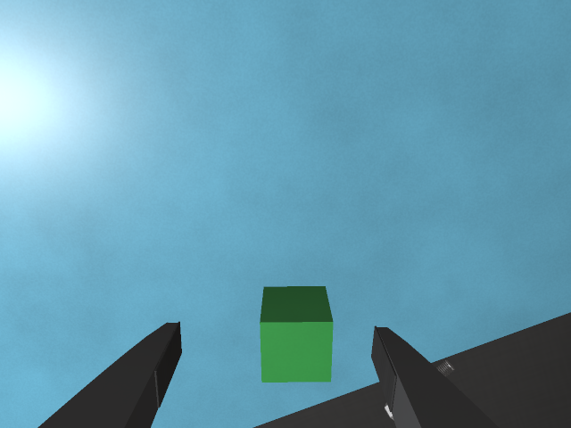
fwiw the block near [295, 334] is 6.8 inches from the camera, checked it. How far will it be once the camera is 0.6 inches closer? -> Going by the figure you gave, it's 6.2 inches.
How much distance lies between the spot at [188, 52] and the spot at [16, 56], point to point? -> It comes to 3.1 inches.
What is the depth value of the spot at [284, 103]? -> 6.9 inches from the camera.
